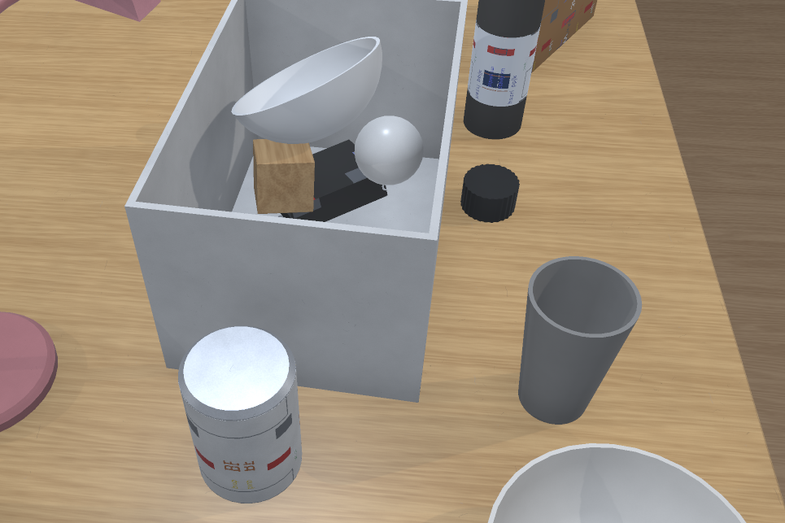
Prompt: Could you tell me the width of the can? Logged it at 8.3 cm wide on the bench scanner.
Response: In reality, the can is 8.3 cm wide.

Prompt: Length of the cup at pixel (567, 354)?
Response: Along its longest axis, the cup at pixel (567, 354) measures 14.5 cm.

